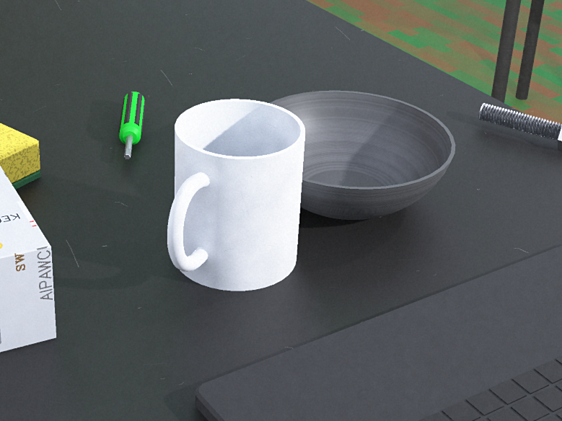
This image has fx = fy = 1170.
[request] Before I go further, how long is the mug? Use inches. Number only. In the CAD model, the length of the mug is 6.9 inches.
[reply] 6.9
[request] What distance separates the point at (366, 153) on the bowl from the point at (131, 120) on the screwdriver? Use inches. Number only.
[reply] 10.1
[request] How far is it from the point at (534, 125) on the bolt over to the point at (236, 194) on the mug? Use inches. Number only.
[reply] 18.4
